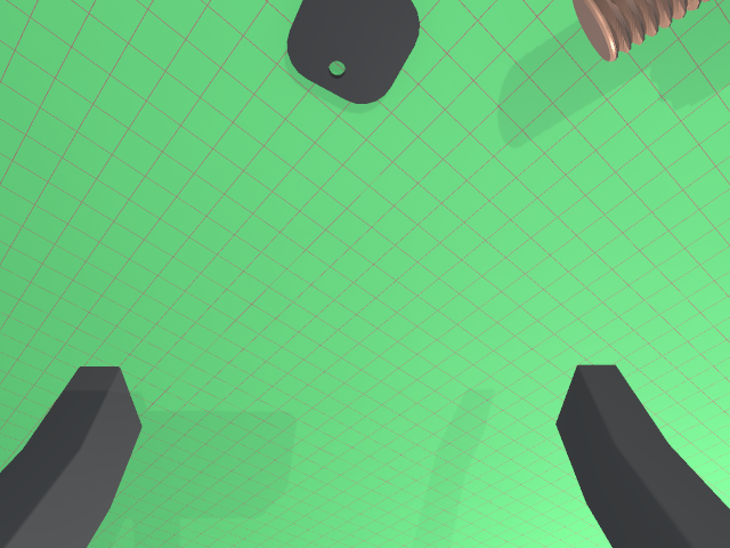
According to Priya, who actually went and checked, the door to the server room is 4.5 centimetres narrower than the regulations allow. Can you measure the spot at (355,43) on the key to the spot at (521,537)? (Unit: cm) Close to 25.2 centimetres.
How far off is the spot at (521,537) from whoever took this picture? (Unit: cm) The spot at (521,537) sits about 26.6 centimetres away.
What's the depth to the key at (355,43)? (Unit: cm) The camera is 11.9 centimetres from the key at (355,43).
